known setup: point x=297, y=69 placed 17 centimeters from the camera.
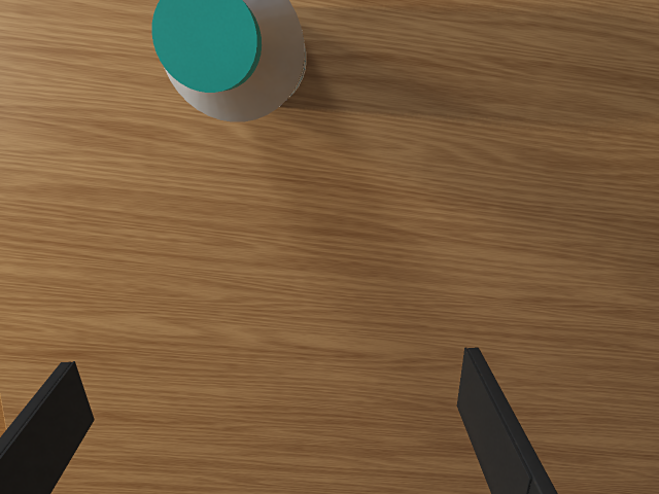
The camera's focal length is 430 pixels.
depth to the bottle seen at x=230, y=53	13 centimeters
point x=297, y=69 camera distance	17 centimeters
